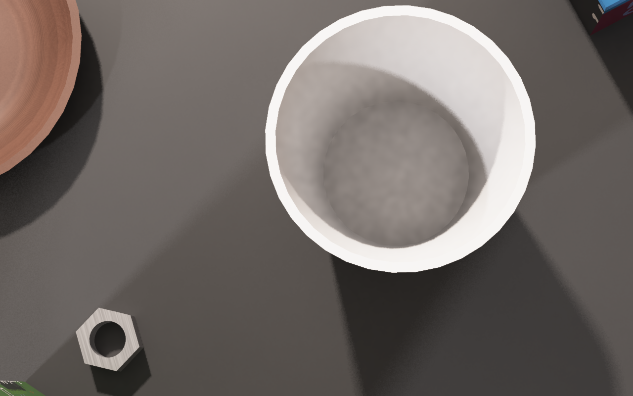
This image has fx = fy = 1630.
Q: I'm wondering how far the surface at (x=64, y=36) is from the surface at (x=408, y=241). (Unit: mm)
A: 137
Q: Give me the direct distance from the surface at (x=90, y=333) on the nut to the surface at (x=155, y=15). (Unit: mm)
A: 114
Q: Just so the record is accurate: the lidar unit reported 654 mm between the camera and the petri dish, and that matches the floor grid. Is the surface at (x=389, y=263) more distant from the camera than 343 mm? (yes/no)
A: Yes
